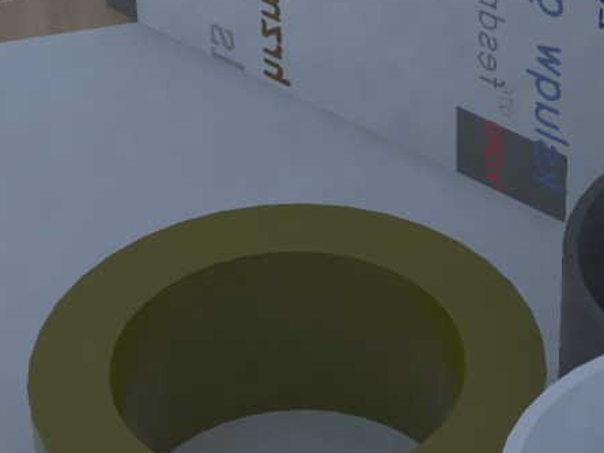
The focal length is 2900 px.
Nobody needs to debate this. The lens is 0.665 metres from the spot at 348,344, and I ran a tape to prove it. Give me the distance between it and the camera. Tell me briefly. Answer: 0.665 metres.
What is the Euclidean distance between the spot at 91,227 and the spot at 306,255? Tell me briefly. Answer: 0.101 metres
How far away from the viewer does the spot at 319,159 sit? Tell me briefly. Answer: That's 0.755 metres.
